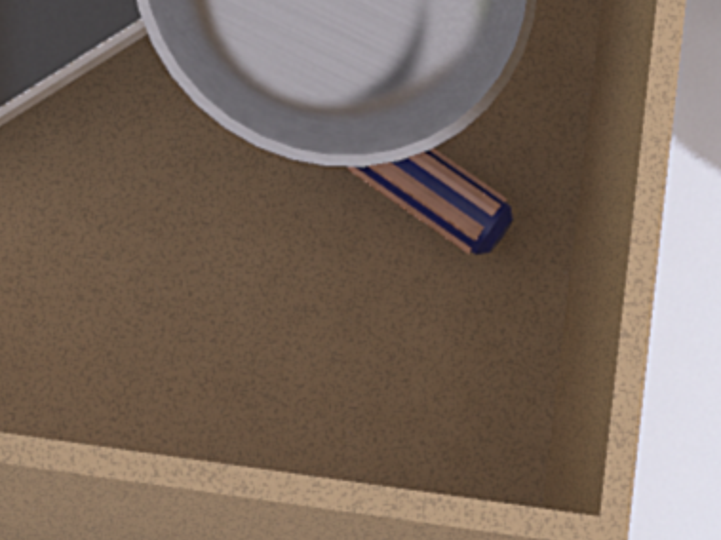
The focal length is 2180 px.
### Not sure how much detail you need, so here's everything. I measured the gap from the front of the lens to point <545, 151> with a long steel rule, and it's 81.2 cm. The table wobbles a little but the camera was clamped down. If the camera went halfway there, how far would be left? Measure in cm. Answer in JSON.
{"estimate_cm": 40.6}

